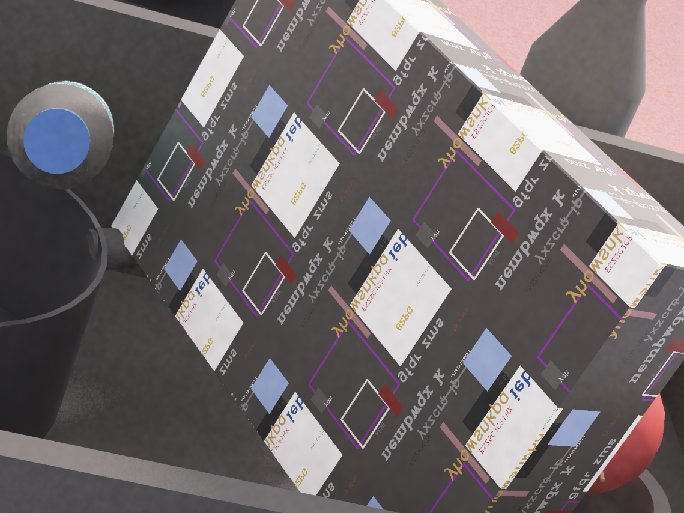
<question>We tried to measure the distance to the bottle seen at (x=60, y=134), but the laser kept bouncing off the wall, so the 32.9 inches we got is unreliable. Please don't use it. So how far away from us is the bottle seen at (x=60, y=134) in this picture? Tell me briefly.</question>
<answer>Somewhere near 29.7 inches.</answer>
